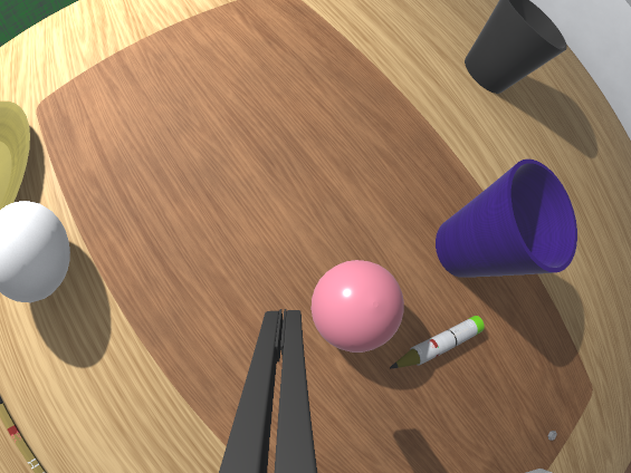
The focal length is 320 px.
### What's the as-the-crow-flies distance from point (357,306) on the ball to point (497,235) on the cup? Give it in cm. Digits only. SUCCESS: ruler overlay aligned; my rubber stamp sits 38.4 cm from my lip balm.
9.2

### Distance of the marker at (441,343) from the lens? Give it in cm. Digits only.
21.1

